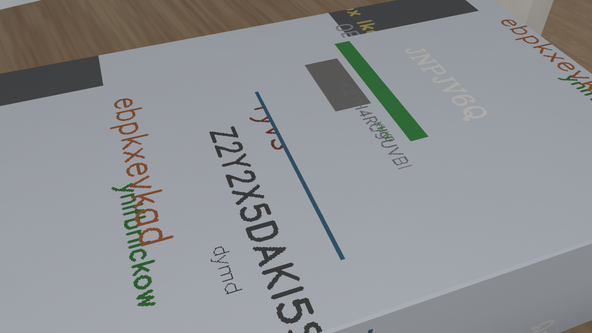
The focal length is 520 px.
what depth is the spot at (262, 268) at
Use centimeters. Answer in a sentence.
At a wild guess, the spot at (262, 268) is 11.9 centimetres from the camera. The camera is 14.1 centimetres from the spot at (262, 268).
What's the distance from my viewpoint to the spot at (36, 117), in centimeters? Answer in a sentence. It's roughly 18.8 centimetres from the lens.
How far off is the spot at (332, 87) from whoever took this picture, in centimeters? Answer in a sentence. That's 20 centimetres.
